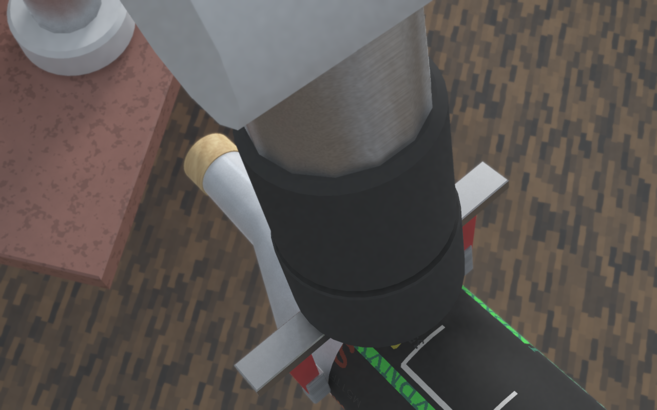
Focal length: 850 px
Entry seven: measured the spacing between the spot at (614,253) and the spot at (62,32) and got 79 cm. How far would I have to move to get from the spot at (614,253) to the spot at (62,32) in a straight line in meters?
0.79 m
